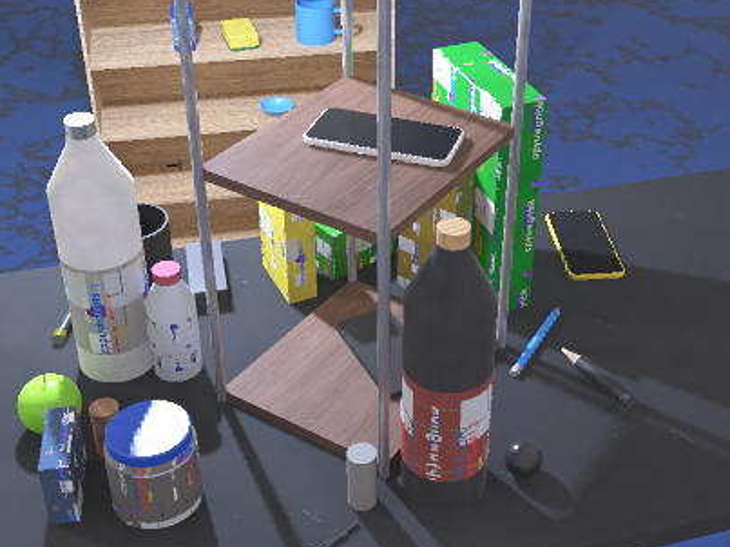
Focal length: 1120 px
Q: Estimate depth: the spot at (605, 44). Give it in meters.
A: 3.592 metres
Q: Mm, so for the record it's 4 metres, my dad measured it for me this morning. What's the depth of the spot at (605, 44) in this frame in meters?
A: 4 metres
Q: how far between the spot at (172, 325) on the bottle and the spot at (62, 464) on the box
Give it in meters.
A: 0.24 metres
